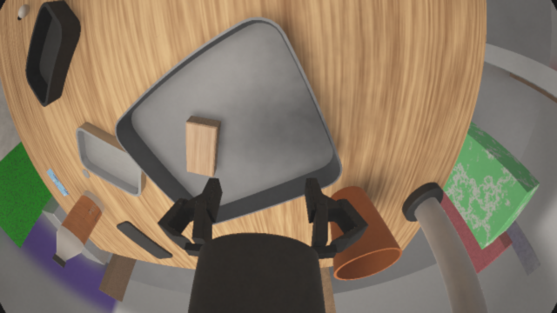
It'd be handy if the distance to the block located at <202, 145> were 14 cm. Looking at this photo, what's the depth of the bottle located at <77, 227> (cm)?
21.4 cm.
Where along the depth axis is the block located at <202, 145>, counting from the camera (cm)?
19.9 cm.
